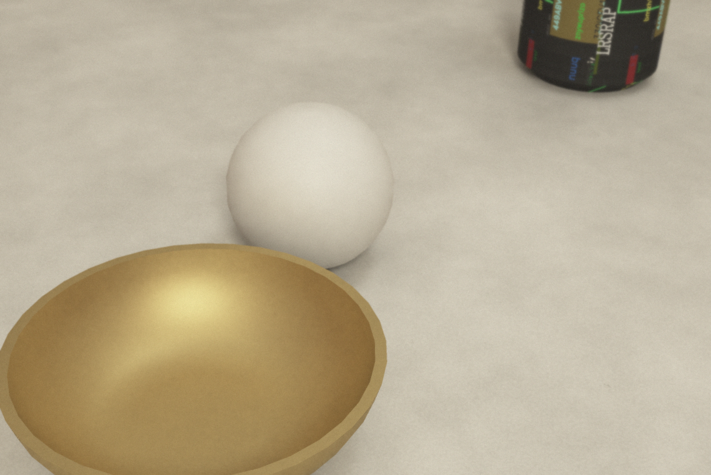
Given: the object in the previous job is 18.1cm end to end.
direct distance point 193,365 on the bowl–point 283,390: 2.8cm
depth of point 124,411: 27.6cm
